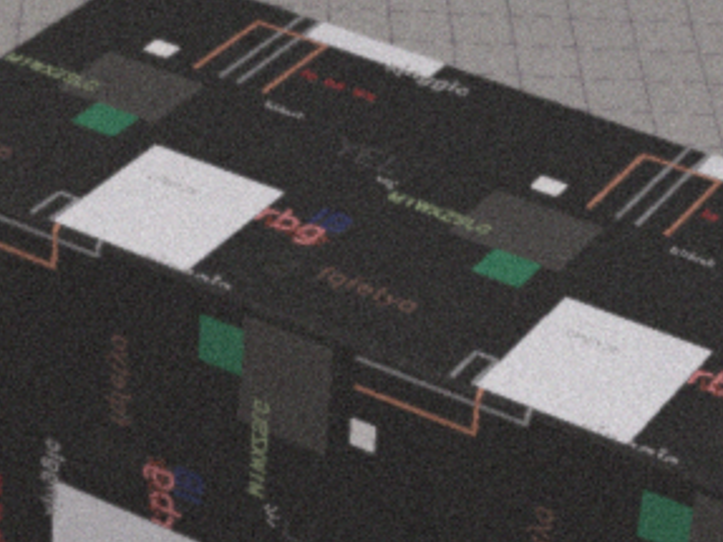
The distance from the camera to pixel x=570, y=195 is 14.8 inches.
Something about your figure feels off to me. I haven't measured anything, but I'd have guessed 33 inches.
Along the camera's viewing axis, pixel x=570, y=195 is 14.8 inches out.
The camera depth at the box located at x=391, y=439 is 13.7 inches.
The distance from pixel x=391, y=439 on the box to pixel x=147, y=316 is 1.4 inches.
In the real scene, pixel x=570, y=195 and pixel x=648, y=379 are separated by 1.6 inches, point to point.
